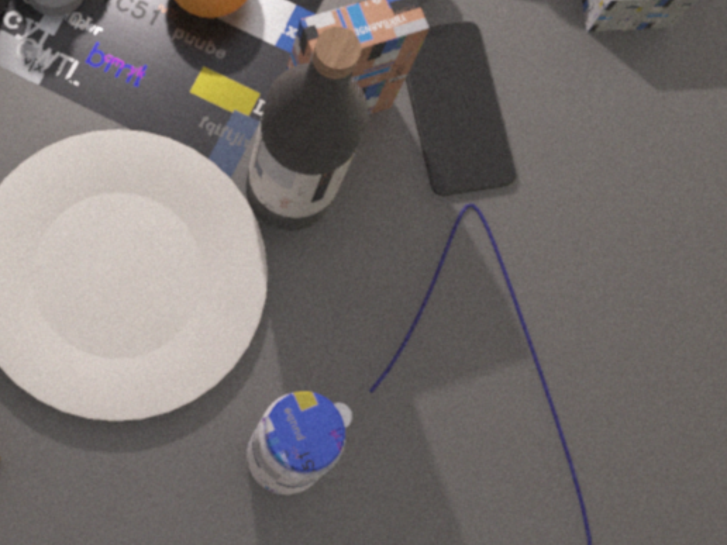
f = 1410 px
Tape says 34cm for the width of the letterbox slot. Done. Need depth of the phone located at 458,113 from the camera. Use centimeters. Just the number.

122.5

